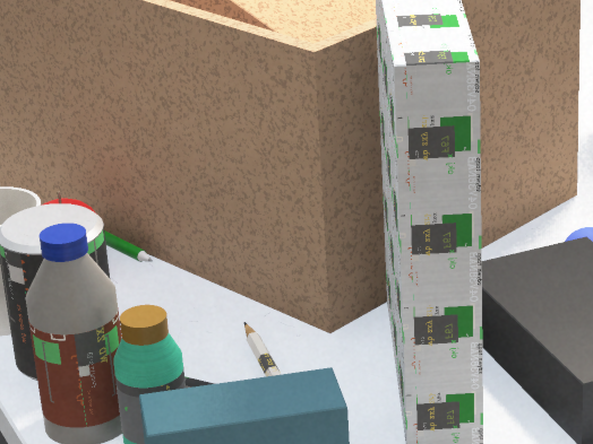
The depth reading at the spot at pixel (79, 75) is 141 centimeters.
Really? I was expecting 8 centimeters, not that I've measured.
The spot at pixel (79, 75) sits 141 centimeters from the camera.
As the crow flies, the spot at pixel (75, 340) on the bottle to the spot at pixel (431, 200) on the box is 25 centimeters.
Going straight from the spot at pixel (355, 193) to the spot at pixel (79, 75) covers 27 centimeters.
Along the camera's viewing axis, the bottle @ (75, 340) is 115 centimeters out.
